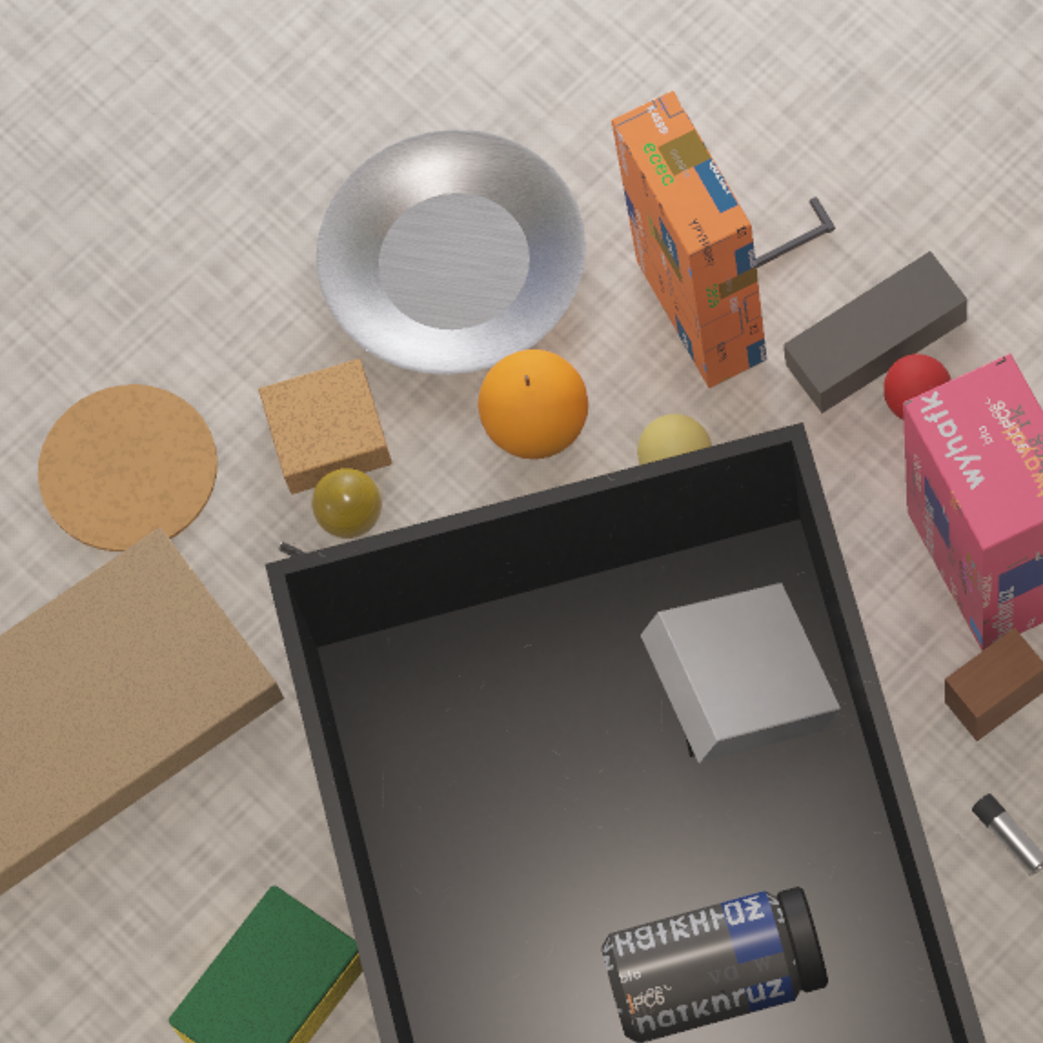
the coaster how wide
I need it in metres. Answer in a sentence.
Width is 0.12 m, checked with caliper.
No need to estimate: it's 0.12 m.
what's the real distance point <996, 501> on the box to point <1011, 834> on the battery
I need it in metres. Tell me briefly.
0.24 m
